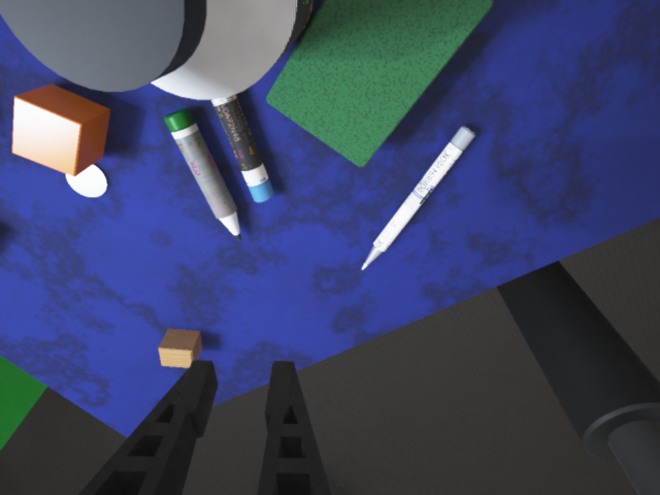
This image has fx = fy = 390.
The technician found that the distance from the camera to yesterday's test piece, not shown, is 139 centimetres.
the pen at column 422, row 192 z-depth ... 24.7 centimetres
